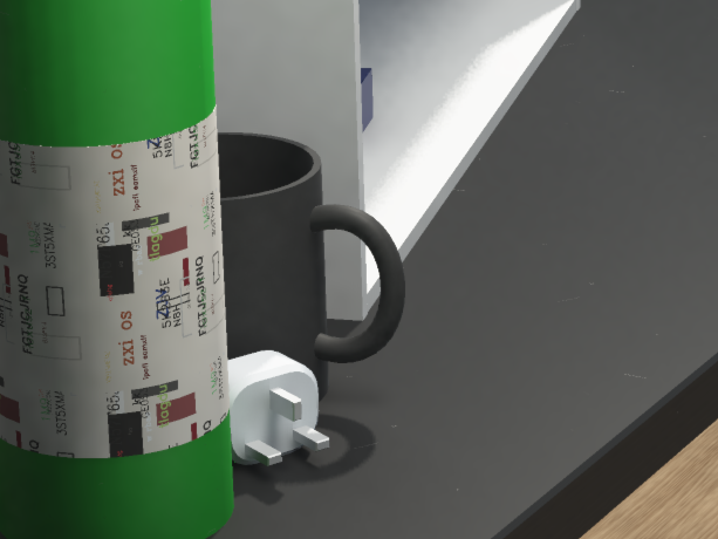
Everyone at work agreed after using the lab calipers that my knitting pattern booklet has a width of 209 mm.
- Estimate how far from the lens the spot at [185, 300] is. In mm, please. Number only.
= 1099
